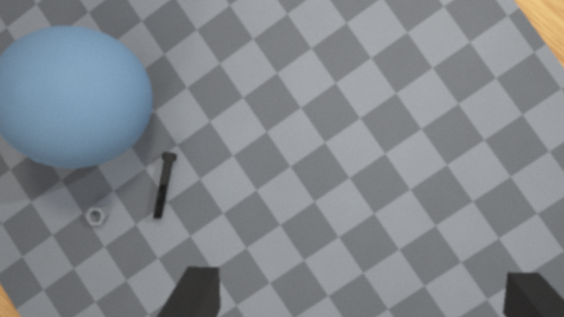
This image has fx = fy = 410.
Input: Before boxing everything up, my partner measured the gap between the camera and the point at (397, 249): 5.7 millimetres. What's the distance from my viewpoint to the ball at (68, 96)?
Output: 174 millimetres.
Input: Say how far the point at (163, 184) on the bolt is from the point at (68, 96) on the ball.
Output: 71 millimetres.
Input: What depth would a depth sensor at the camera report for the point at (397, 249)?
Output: I think there's been a mix-up: it looks like 213 millimetres, not 5.7 millimetres.
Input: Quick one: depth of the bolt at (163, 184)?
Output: 229 millimetres.
